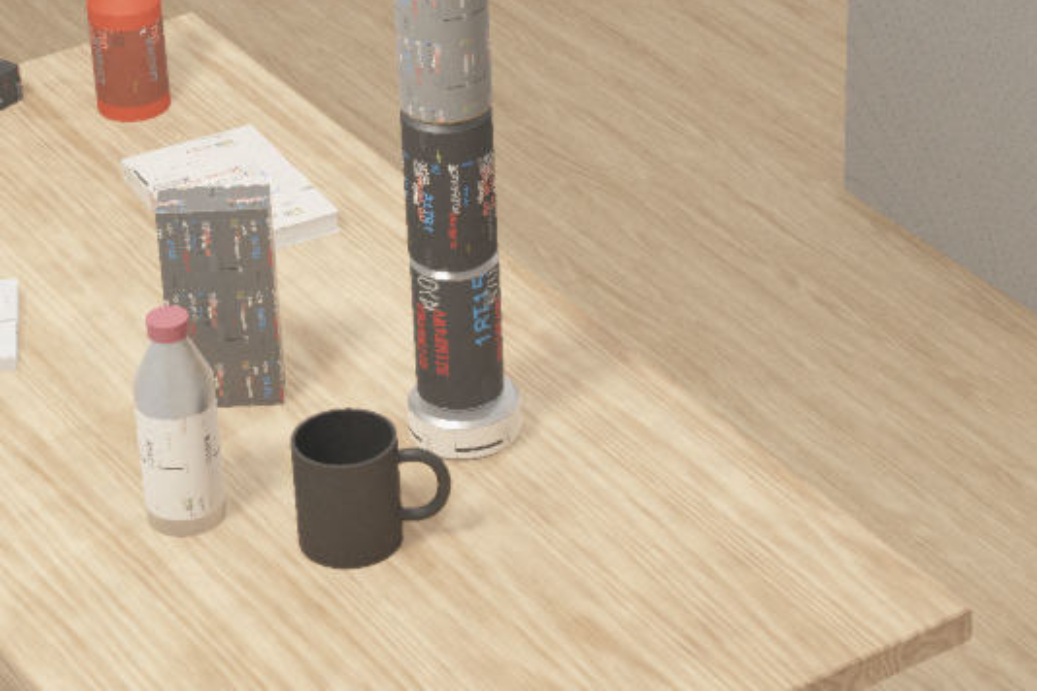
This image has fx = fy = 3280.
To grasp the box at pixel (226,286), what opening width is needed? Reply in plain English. Just about 0.08m.
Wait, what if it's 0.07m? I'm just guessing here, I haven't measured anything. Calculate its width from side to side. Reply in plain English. Approximately 0.08m.
